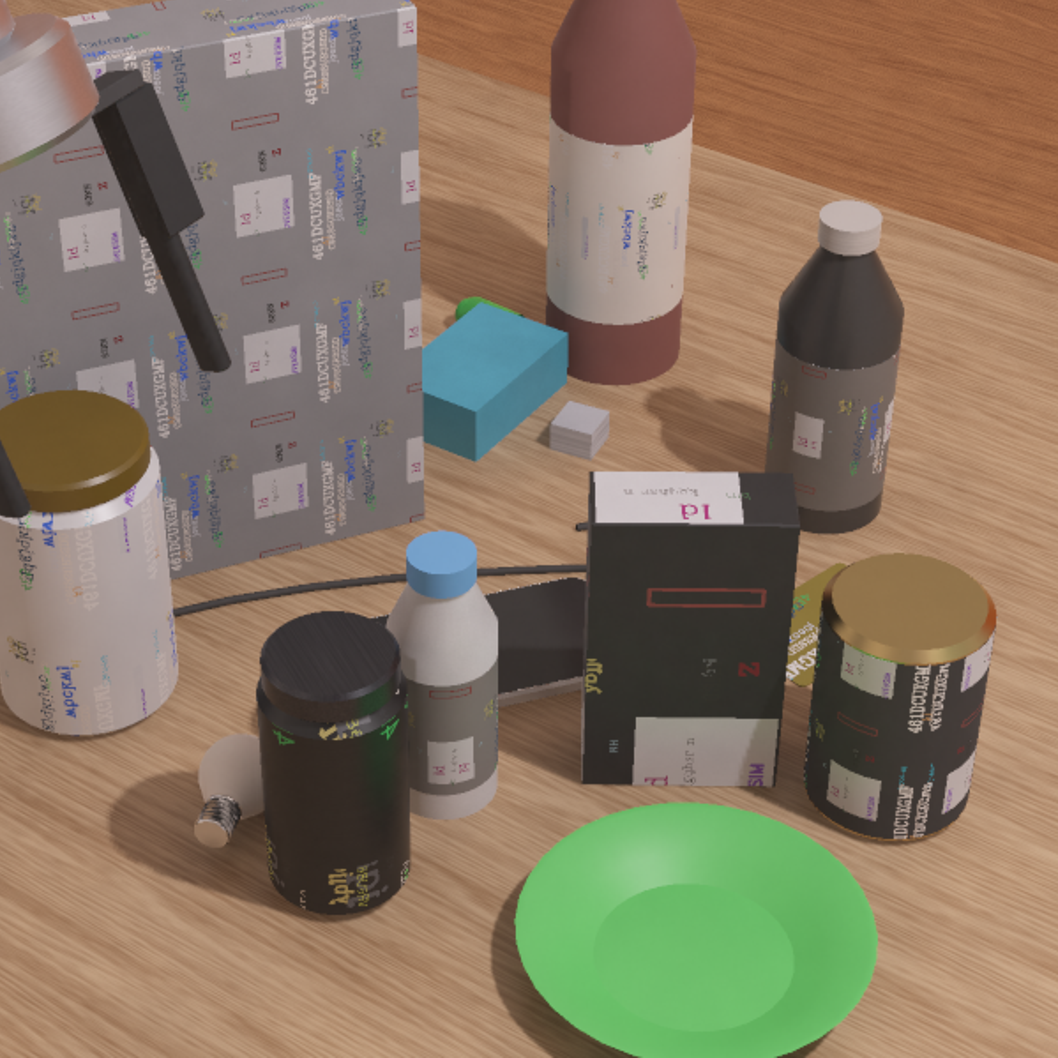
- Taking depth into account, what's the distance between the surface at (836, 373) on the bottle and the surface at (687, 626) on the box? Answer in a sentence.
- I get 207 mm.
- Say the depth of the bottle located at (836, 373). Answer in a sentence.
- I'd say 1243 mm.
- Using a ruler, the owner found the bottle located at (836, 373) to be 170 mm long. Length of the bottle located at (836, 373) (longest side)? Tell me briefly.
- Based on your figure, 170 mm.
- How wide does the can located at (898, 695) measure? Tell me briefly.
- 71 mm wide.
